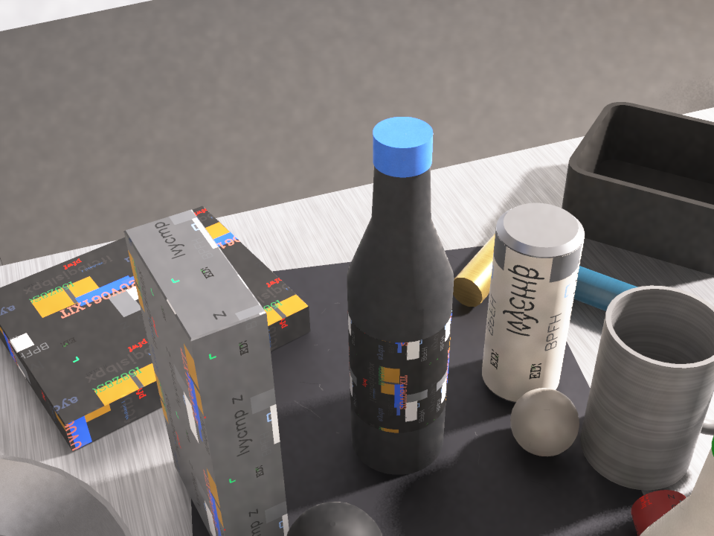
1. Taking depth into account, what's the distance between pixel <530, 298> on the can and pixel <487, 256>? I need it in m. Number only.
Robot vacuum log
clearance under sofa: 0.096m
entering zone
0.148
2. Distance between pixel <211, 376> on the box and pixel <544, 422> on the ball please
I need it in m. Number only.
0.233
